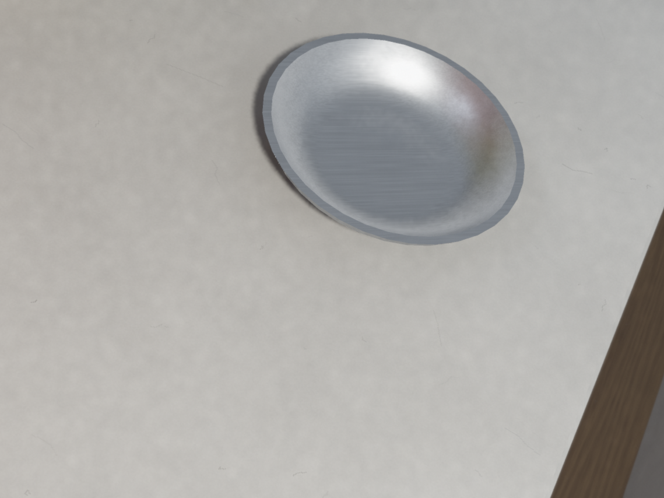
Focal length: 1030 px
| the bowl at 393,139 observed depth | 37.3 centimeters |
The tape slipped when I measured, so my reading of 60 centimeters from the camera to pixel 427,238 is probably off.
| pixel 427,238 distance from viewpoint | 33 centimeters |
